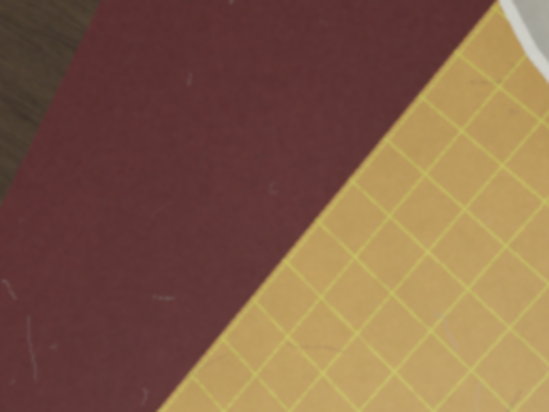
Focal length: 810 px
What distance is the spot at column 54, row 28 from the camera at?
146.4 centimetres
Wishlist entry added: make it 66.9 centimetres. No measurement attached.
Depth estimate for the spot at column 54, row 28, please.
146.4 centimetres
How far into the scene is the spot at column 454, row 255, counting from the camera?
26.8 centimetres
